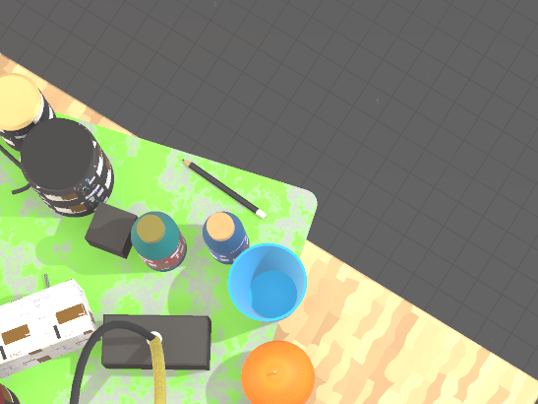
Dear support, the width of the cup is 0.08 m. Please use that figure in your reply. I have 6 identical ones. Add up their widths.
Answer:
0.48 m
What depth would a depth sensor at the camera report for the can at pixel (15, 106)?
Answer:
2.4 m
